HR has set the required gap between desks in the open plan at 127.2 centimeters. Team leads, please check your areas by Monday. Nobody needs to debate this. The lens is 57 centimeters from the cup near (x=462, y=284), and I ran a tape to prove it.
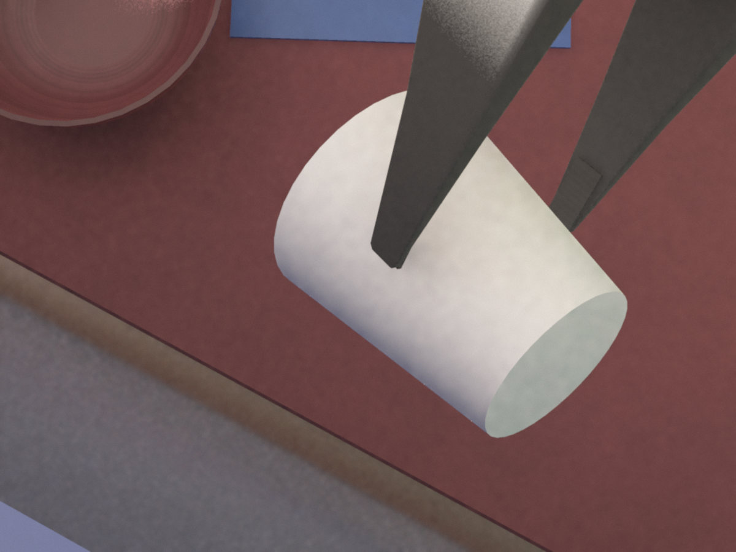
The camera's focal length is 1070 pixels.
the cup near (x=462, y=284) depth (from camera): 57 centimeters
